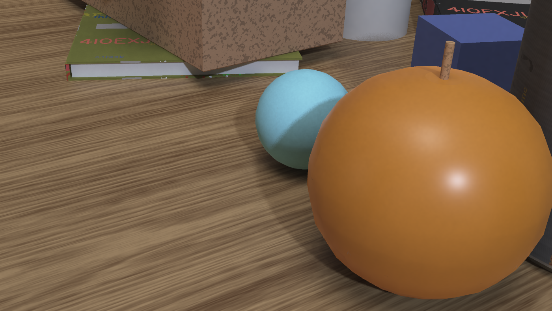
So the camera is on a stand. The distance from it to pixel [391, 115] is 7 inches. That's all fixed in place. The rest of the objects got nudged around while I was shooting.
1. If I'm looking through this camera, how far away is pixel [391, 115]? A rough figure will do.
I'll go with the given 7 inches.
